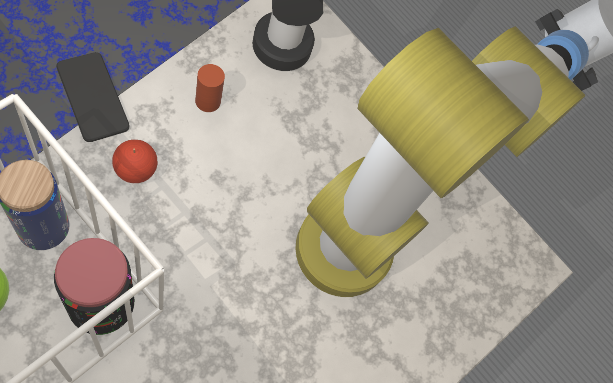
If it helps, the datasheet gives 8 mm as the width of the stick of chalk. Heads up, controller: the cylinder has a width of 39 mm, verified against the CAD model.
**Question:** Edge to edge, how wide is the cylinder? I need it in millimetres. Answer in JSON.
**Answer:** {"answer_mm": 39}

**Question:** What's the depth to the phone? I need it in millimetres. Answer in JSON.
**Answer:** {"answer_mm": 1069}

